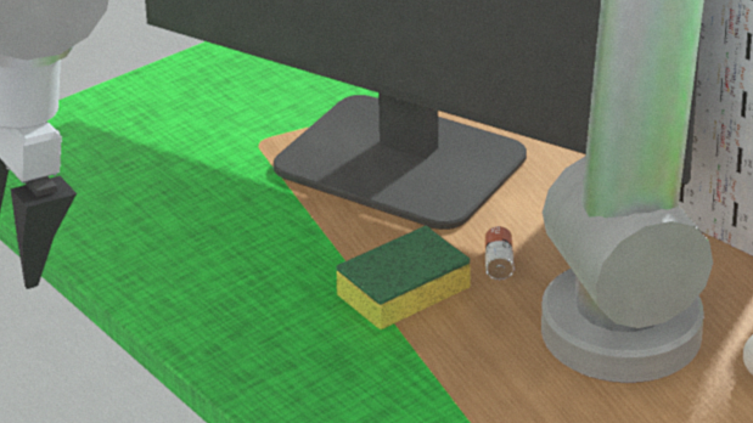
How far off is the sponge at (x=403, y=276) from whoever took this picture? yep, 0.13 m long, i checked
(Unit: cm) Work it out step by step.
Physical size = 13.0 cm (given)
Edges: (348, 302), (458, 250)
Apparent size = sqrt((458 - 348)^2 + (302 - 250)^2) = 122 px
Focal length: about 2050 px
Depth = focal length * physical size / apparent size = 2050 * 13.0 / 122 = 218.4 cm
